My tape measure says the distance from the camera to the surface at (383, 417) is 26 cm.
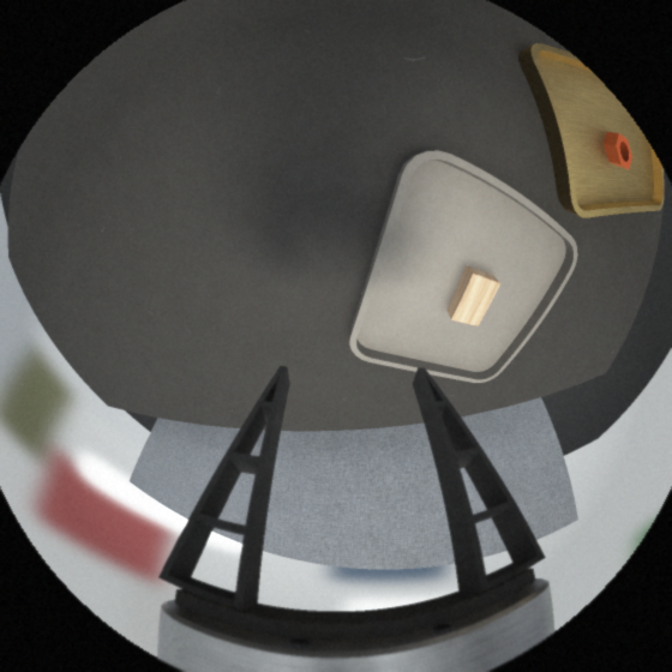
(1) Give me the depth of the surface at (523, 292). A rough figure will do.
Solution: Roughly 13 cm.
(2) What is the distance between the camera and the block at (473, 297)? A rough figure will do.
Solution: Roughly 13 cm.
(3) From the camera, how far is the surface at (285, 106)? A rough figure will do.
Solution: Roughly 8 cm.
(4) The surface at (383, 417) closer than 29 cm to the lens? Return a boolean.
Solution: True
